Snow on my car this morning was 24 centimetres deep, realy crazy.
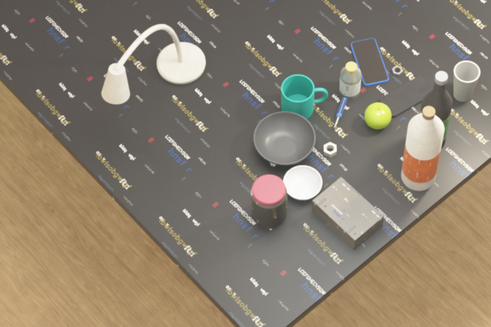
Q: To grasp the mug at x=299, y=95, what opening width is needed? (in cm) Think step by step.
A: Distance ≈ 376.1 cm
Edge pixels: (281, 89), (320, 102)
Size in pixels = √((320 - 281)² + (102 - 89)²) = 41 px
Focal length ≈ 1440 px
Real size = distance · size in pixels / focal length = 376.1 · 41 / 1440 = 10.7 cm
